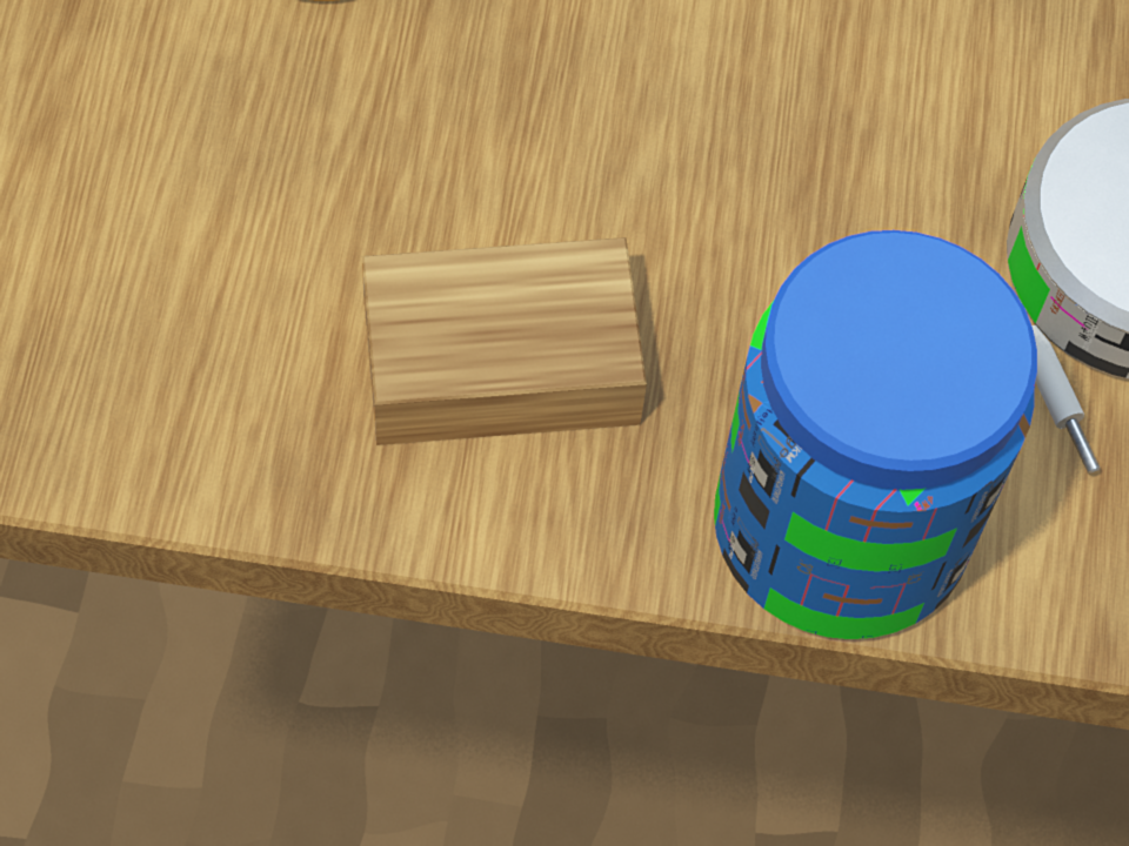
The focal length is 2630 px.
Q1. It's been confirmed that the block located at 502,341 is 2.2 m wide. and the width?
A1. About 2.2 inches, going by the photo. Is 2.2 m a typo?

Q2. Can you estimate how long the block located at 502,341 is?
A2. approx. 3.1 inches

